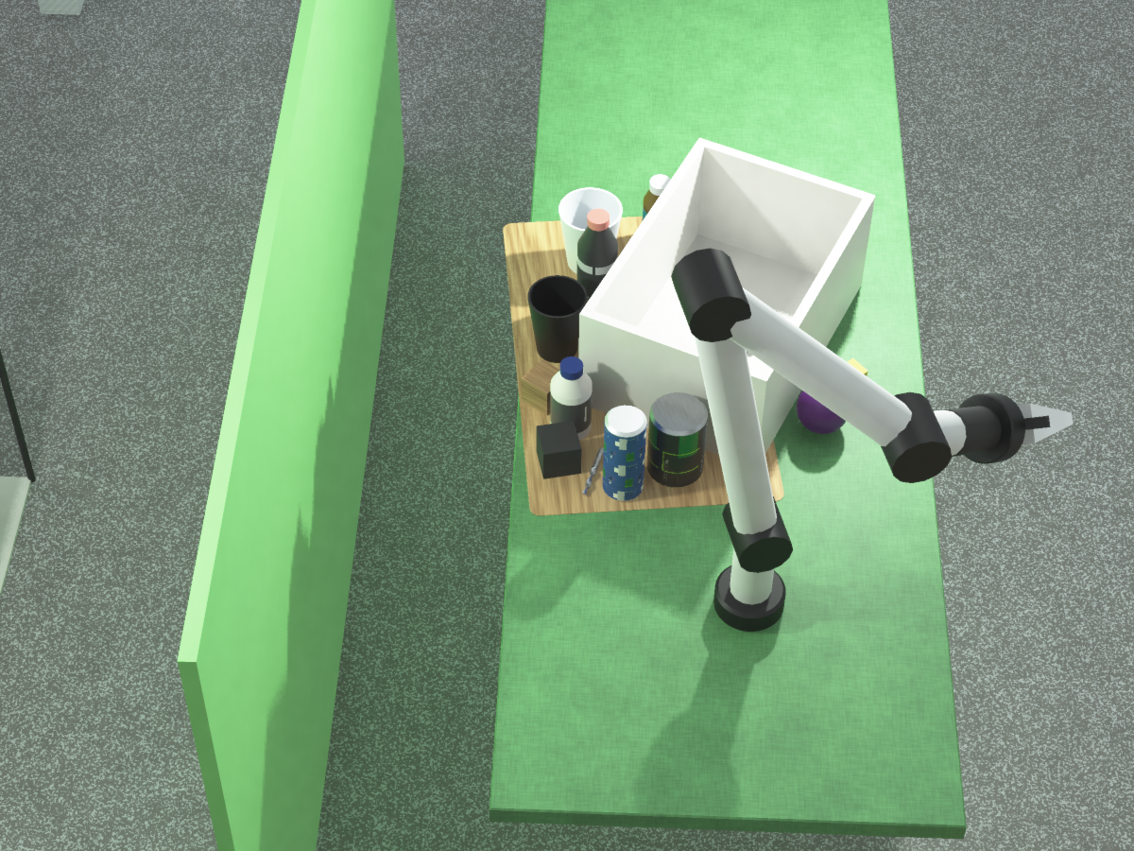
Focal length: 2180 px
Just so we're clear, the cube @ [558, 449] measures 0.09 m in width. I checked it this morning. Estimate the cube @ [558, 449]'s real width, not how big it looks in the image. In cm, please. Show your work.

Actual size: about 9.0 cm, as given
No estimate is needed, so the answer is 9.0 cm.
